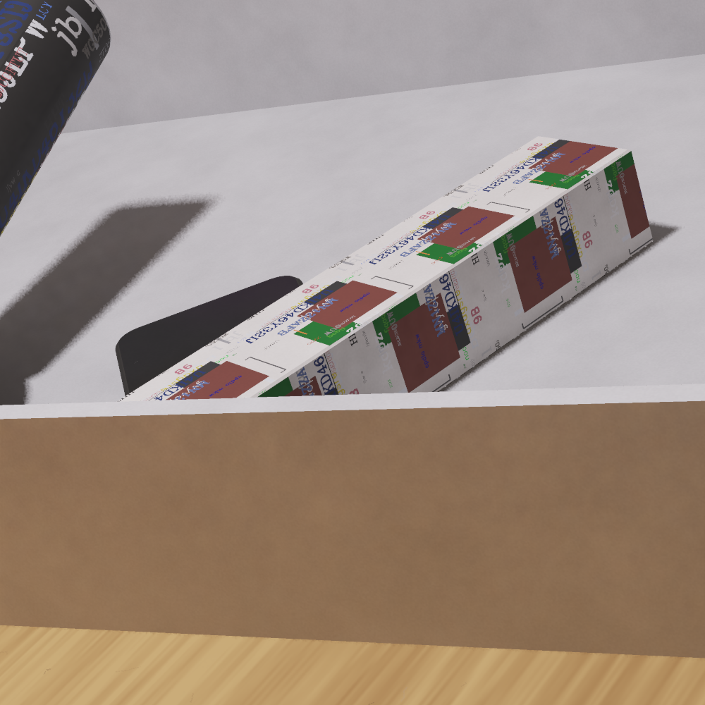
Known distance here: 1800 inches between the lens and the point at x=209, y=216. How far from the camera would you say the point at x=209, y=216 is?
It looks closer to 31.1 inches, so I'd double-check that 1800 inches.

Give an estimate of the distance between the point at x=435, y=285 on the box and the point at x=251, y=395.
Estimated: 3 inches.

